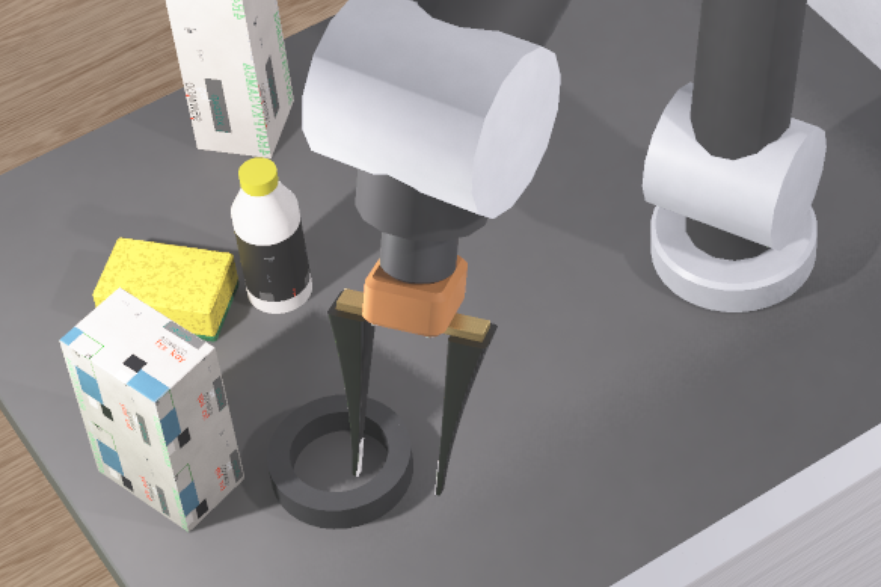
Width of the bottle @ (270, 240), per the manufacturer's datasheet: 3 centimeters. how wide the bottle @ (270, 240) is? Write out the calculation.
Real span = 3.0 cm (given)
So the width is 3.0 cm.
